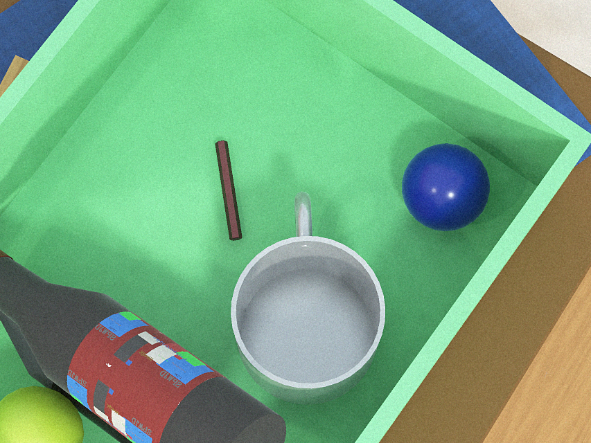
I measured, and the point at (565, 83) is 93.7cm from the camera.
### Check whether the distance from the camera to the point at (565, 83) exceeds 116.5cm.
No

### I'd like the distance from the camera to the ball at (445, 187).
86.7cm

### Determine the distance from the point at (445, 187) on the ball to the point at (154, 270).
18cm

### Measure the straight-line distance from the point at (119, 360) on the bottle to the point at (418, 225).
22.7cm

